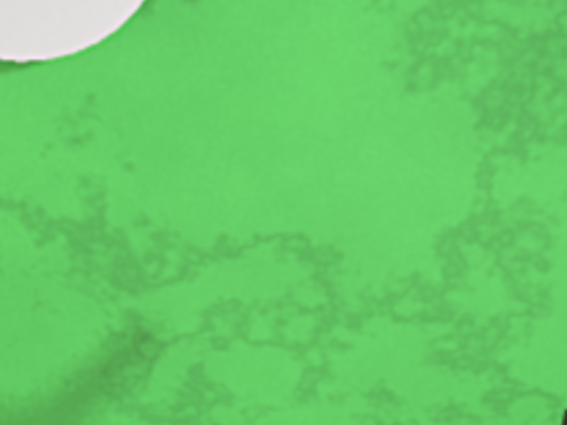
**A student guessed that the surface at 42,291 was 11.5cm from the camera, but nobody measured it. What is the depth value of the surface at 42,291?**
about 20.9cm

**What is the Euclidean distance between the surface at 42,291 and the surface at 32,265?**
about 0.8cm

